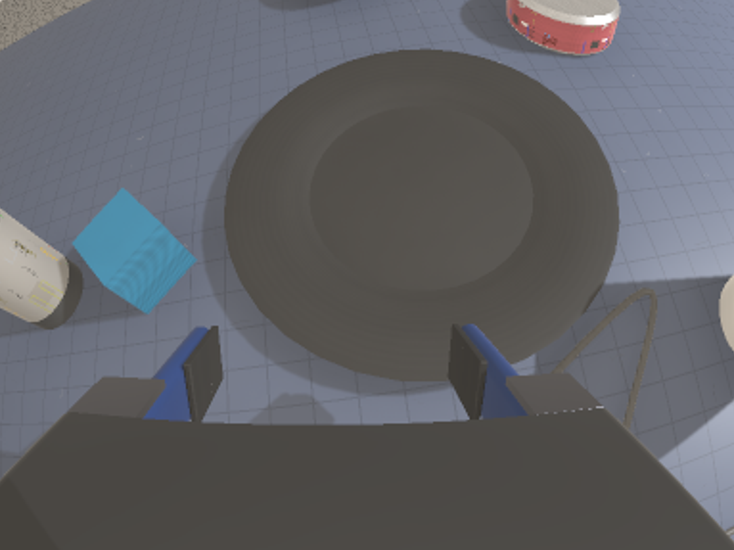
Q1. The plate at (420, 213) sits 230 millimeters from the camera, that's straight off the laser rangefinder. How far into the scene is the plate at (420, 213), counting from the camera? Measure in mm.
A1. 230

